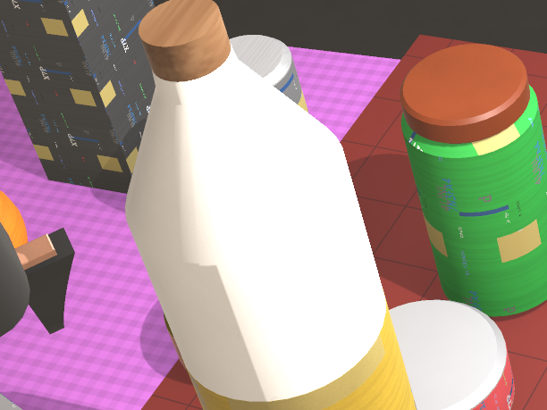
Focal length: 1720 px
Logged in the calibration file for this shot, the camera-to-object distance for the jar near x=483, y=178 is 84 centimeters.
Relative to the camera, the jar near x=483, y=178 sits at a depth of 84 centimeters.
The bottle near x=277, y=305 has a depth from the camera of 65.7 centimeters.
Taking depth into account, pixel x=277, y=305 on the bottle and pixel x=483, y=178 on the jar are 21.6 centimeters apart.
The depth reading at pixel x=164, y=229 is 64.7 centimeters.
